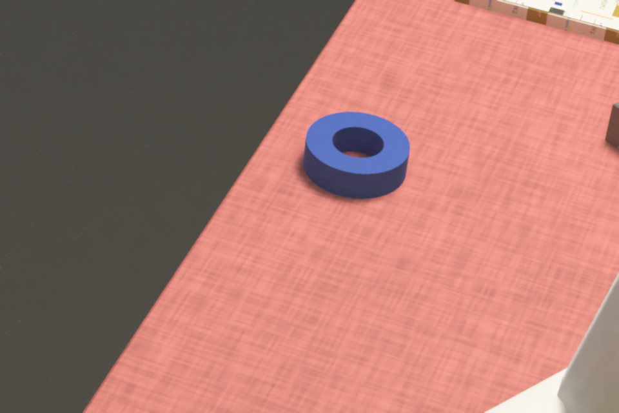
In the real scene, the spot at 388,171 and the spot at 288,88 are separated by 135cm, point to point.
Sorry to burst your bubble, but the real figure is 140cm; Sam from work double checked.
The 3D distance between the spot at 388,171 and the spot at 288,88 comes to 140cm.
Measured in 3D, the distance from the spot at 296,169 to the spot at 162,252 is 110cm.
